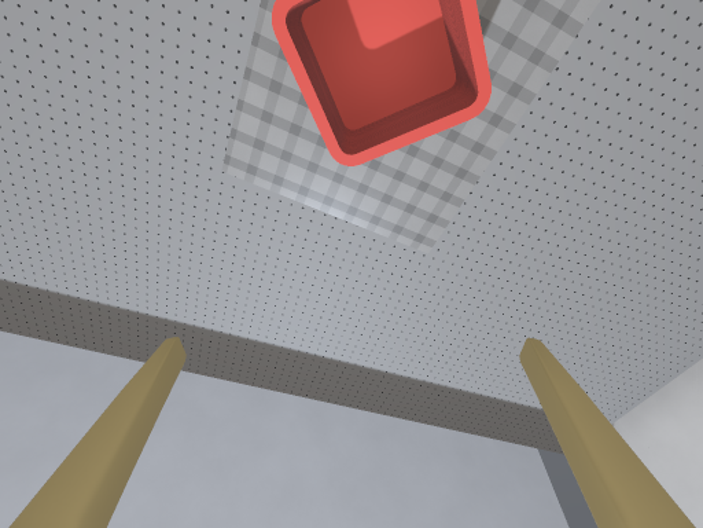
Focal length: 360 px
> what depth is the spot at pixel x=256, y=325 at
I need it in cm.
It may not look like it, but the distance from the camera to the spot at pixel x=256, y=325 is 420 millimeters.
42 cm
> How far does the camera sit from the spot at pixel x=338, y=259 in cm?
Approx. 36.3 cm
